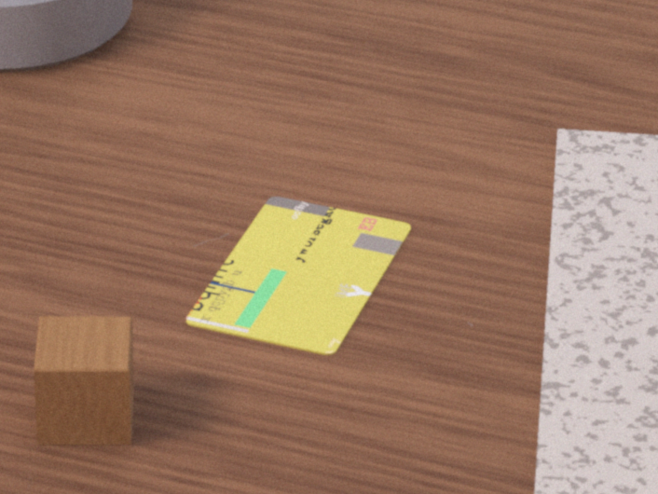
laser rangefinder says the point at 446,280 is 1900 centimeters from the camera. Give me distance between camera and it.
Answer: About 107.1 centimeters, going by the photo. Is 1900 centimeters a typo?
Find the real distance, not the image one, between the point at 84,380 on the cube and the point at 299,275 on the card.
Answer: About 12.2 centimeters
